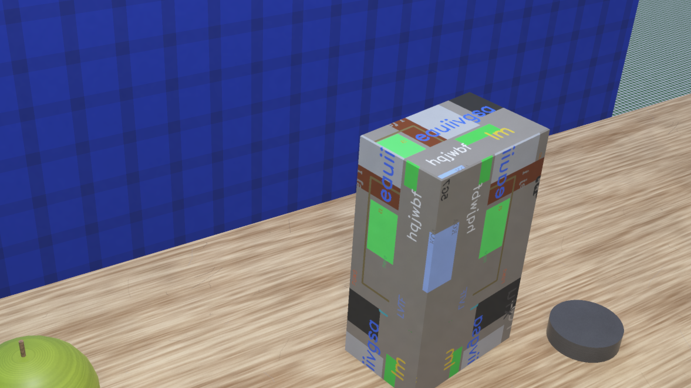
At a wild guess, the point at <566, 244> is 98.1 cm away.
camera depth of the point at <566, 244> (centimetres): 72.4
